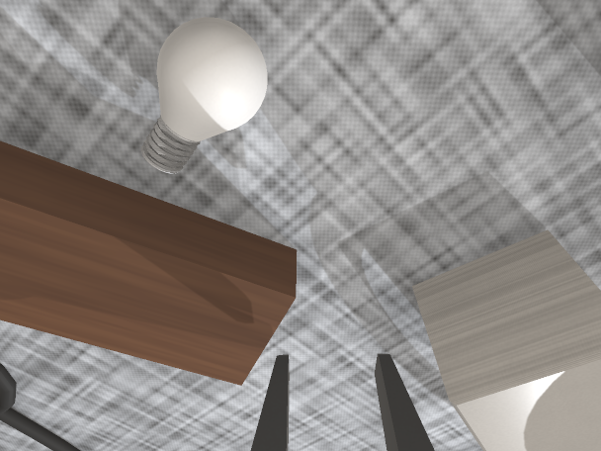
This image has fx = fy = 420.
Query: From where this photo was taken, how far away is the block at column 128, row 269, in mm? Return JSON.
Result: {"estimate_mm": 119}
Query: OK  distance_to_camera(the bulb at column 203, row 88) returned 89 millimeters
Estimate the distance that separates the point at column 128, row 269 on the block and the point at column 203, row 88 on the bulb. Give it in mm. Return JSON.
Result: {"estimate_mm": 59}
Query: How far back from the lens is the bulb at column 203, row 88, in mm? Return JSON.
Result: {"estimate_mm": 89}
